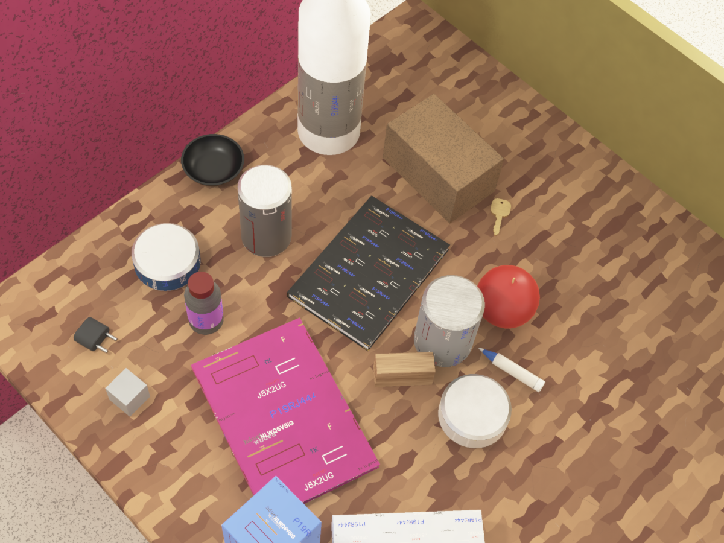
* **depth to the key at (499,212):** 146 cm
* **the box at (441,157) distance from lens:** 141 cm
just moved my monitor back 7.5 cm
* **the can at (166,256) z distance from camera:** 136 cm
